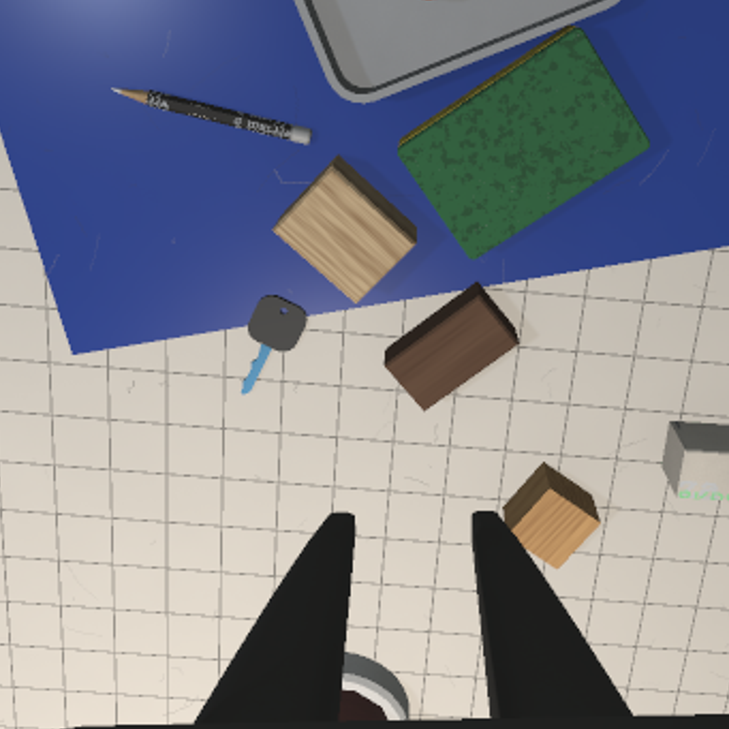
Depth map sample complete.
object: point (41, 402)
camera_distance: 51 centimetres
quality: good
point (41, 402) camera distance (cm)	51
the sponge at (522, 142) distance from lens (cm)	41
